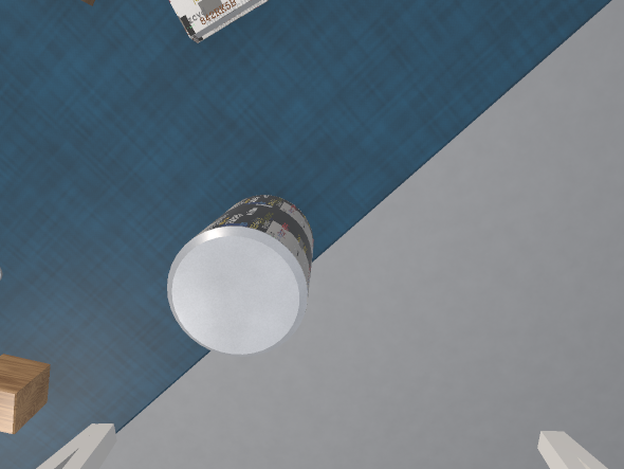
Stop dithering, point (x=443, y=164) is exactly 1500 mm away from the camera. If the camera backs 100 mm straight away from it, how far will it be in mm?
1600 mm.
